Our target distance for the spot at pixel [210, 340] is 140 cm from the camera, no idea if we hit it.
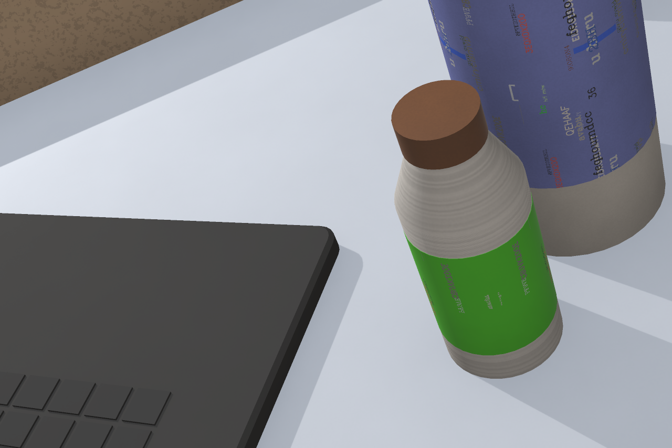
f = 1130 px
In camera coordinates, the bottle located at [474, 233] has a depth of 38 cm.
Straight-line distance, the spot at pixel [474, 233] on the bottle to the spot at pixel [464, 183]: 2 cm.
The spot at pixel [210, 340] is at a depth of 48 cm.
